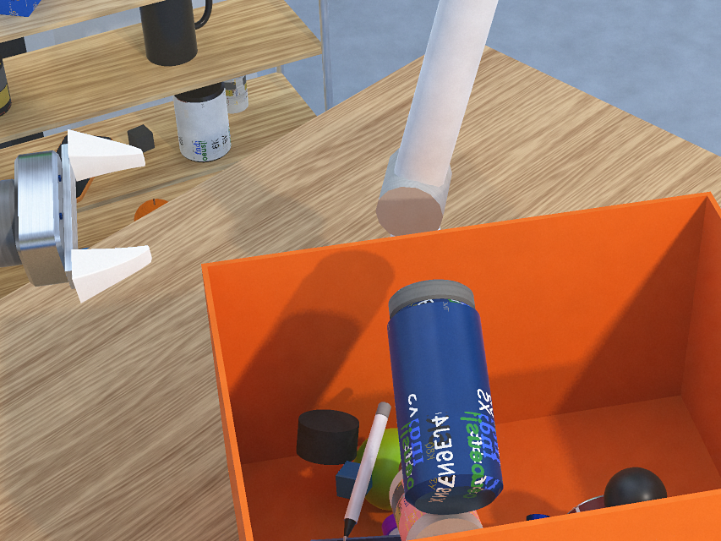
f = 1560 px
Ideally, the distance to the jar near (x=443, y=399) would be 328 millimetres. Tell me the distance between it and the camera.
1035 millimetres.
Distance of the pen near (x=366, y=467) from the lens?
1190 millimetres.
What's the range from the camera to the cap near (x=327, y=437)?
1218 millimetres.
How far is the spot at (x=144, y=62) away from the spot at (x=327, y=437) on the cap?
1082 millimetres.
